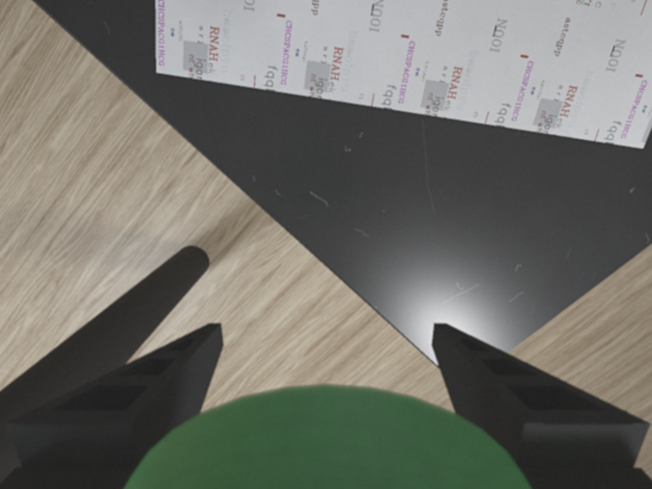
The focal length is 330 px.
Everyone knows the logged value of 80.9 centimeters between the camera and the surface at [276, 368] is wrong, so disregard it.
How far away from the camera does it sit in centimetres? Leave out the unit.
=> 101.7
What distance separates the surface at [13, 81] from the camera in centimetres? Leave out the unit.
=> 77.2
